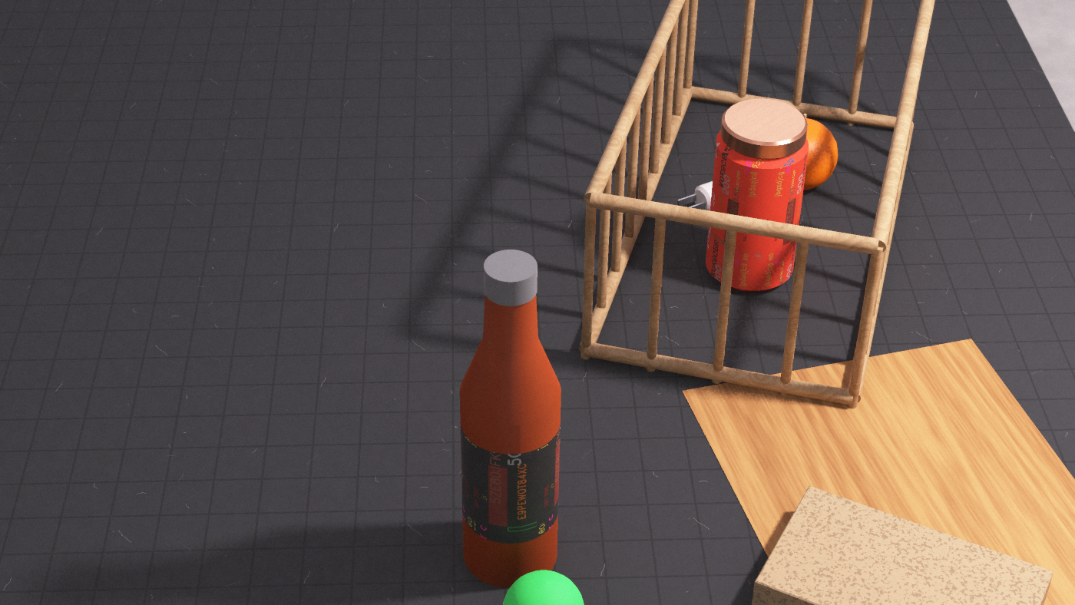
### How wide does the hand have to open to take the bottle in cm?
It measures about 5.9cm.

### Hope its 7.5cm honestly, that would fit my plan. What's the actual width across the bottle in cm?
My estimate is 5.9cm.

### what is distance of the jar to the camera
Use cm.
Estimated at 126.6cm.

